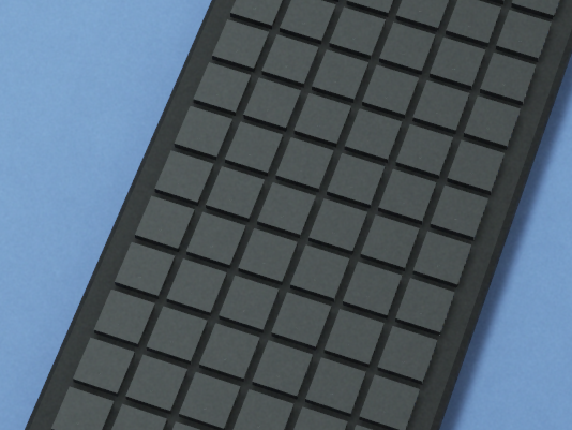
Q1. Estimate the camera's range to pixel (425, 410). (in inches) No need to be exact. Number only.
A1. 32

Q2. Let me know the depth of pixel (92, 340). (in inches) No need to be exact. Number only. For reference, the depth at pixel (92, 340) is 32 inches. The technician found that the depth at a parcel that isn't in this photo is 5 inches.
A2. 32

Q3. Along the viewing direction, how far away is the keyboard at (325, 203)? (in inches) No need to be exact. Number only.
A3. 33

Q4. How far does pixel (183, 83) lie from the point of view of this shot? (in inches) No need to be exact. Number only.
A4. 34

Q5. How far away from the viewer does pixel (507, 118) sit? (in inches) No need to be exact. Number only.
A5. 33

